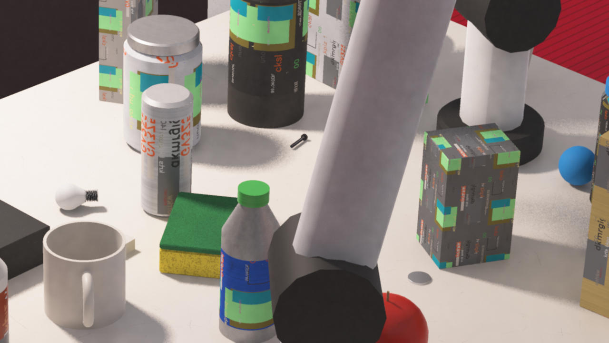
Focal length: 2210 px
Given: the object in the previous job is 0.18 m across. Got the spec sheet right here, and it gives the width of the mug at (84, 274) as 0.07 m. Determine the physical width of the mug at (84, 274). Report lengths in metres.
0.07 m
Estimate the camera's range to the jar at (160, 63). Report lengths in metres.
2.13 m
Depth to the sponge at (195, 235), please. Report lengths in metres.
1.99 m
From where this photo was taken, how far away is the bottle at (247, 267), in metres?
1.85 m
